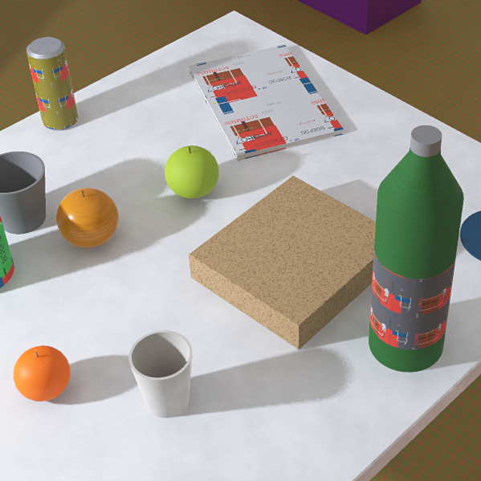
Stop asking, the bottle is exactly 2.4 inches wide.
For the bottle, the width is 2.4 inches.
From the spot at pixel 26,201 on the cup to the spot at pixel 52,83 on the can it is 6.3 inches.
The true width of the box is 5.2 inches.
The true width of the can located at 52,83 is 1.5 inches.
